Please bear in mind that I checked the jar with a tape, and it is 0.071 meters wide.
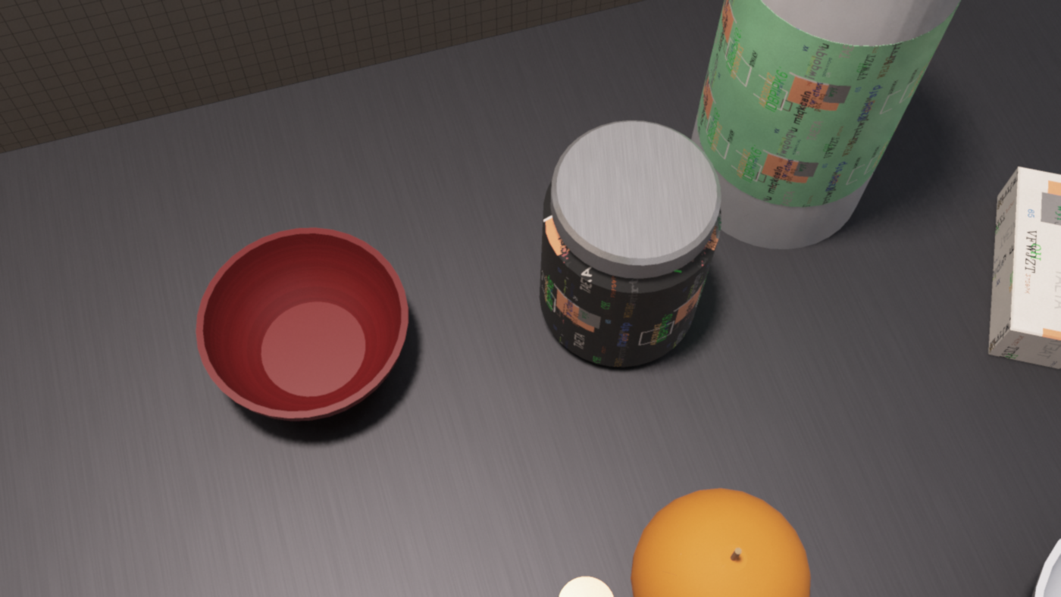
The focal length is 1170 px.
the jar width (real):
0.071 meters
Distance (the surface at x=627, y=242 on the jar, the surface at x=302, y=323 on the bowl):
0.173 meters
